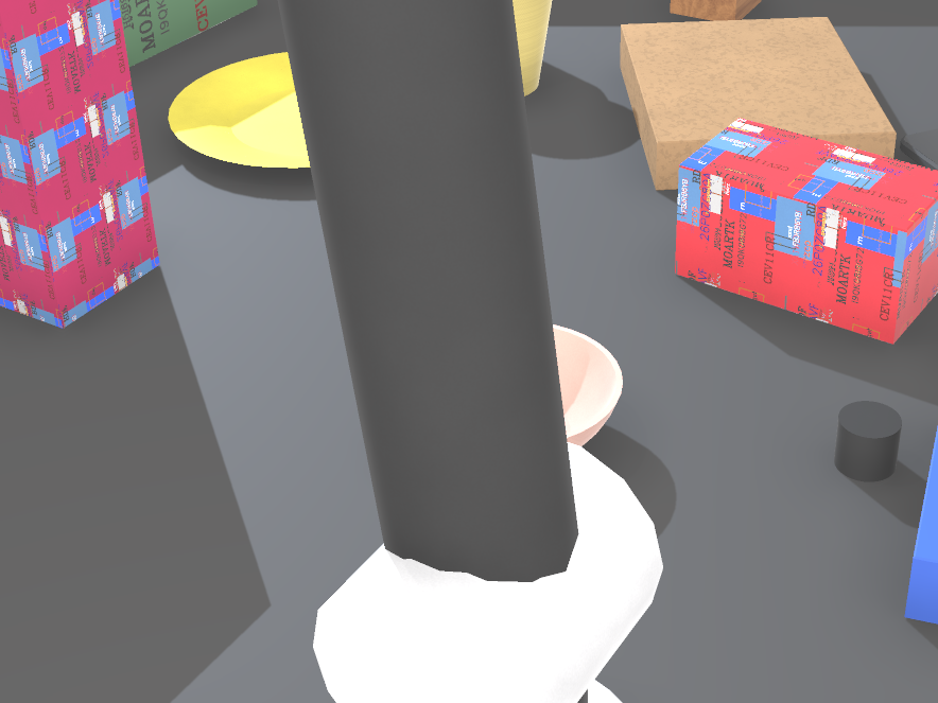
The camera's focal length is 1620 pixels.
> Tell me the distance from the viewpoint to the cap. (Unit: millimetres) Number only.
747
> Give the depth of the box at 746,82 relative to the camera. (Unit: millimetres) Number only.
1059
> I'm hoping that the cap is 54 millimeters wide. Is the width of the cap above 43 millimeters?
No
